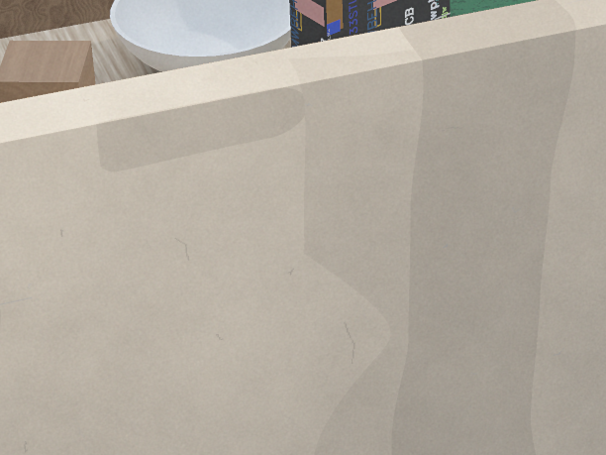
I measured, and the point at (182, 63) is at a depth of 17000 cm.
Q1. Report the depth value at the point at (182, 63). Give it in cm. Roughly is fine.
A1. About 131 cm, going by the photo. Is 17000 cm a typo?

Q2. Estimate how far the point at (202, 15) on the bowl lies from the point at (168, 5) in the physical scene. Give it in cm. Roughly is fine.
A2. about 2 cm

